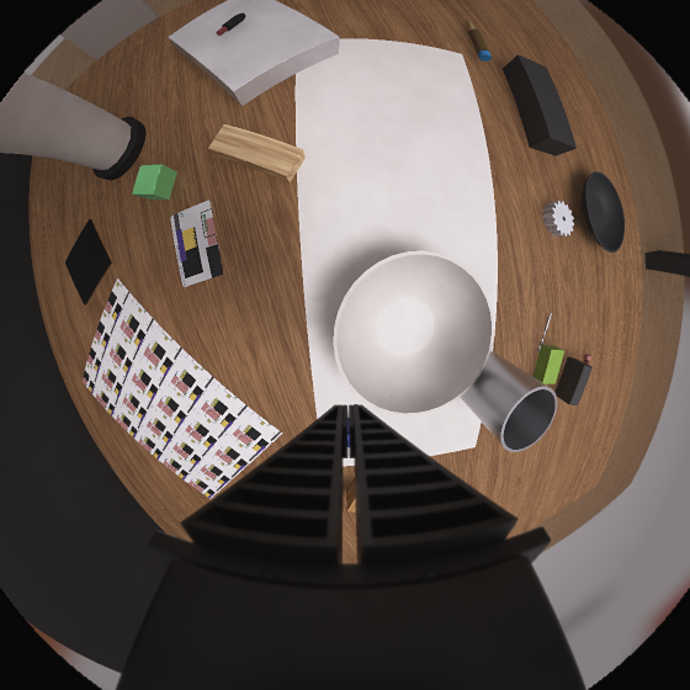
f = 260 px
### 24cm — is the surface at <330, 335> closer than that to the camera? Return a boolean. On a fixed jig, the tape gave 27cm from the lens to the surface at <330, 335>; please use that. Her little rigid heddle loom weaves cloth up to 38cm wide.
False.

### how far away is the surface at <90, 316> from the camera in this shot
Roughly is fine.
It's 25cm away.

